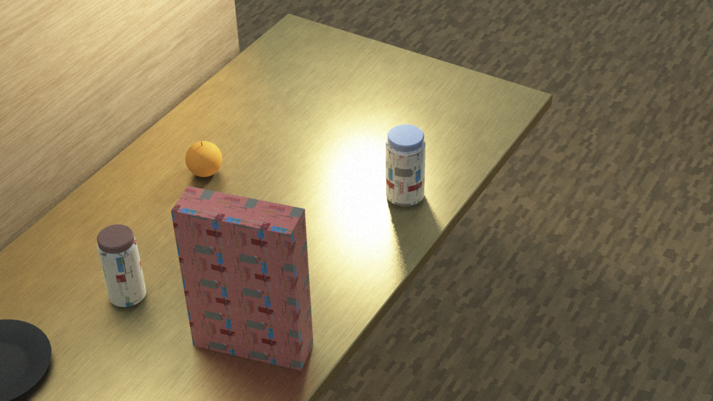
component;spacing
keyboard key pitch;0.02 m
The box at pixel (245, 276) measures 0.2 m across.
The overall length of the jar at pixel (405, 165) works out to 0.16 m.
